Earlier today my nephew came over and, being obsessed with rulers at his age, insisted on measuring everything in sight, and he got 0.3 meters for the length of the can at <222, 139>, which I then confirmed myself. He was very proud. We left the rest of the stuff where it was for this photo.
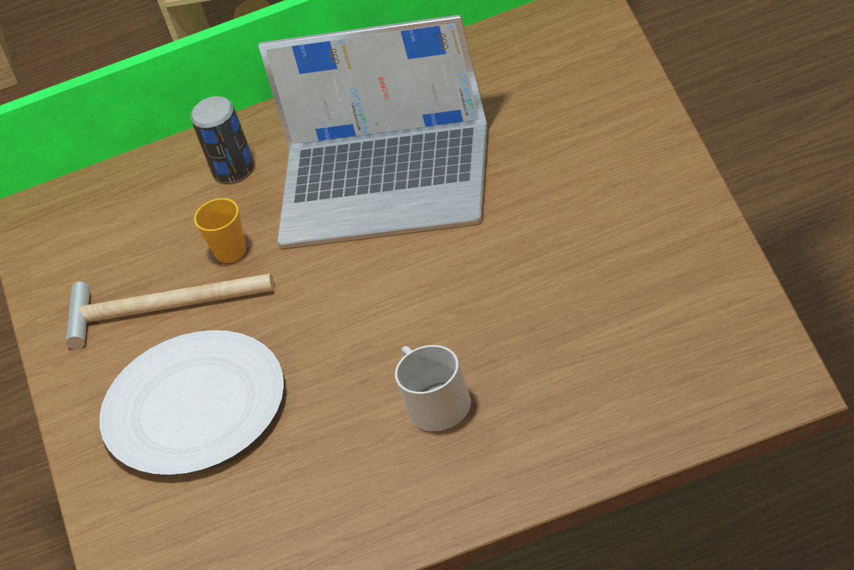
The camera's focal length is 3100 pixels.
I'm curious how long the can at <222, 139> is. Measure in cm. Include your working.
Physical span ~ 30.0 cm (your figure)
So the length is 30.0 cm.
